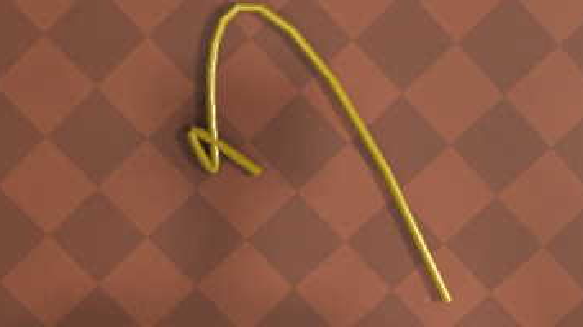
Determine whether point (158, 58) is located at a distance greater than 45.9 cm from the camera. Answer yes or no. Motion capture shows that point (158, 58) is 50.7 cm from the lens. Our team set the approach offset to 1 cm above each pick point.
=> yes
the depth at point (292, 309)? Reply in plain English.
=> The camera is 52.9 cm from point (292, 309).
